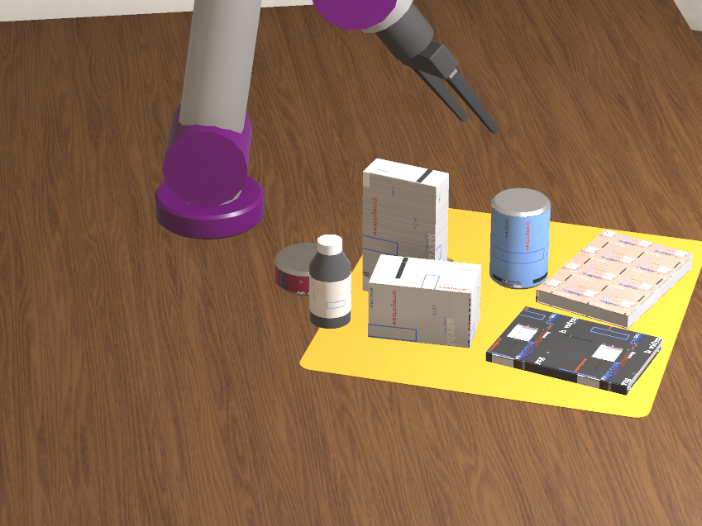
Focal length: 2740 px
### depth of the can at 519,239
3.4 m

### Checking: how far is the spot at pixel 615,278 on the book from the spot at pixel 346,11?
0.48 m

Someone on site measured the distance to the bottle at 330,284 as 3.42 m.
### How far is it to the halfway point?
1.71 m

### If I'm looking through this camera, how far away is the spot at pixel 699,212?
3.73 m

